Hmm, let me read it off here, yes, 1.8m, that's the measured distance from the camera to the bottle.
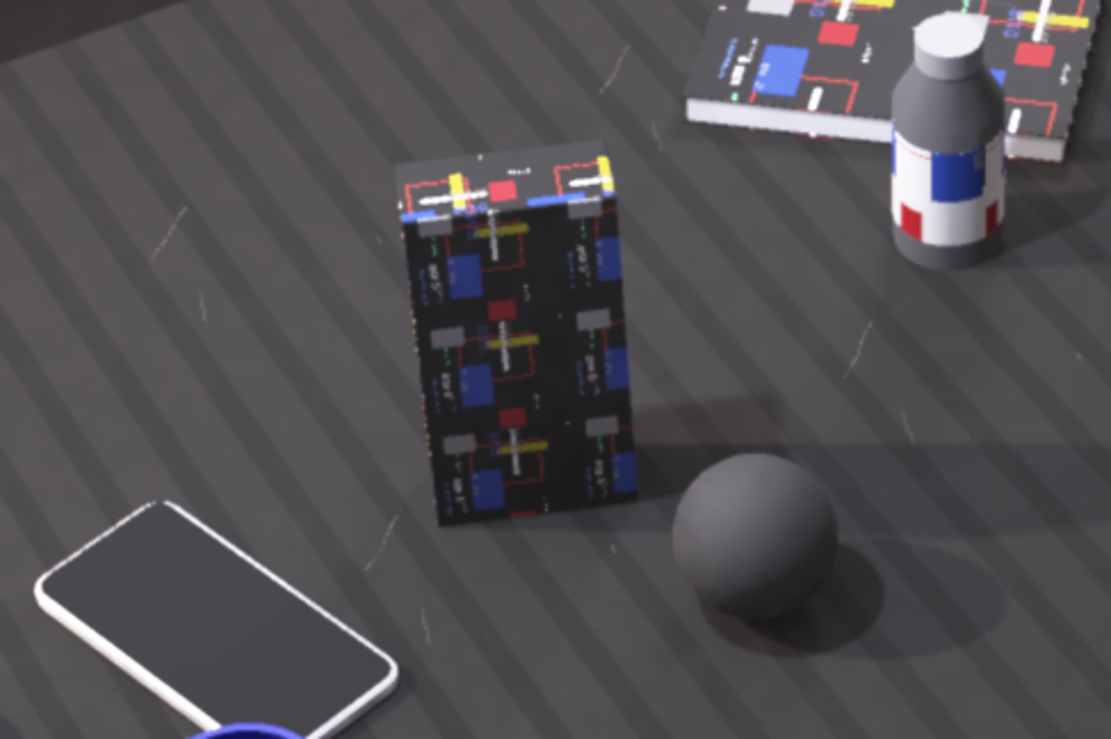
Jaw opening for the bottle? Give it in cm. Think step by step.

Depth = 180.0 cm (your figure)
Endpoints: (893, 142), (1004, 142)
Size in pixels = 1004 - 893 = 111 px
Focal length ≈ 4110 px
Real size = depth × size in pixels / focal length = 180.0 × 111 / 4110 = 4.9 cm
